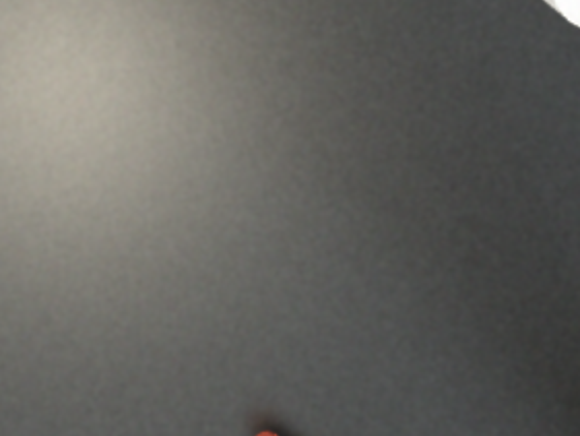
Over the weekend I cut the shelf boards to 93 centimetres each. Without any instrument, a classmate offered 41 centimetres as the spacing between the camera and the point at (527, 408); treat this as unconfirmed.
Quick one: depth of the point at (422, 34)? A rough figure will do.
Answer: 30 centimetres.
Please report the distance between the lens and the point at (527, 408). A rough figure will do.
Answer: 39 centimetres.
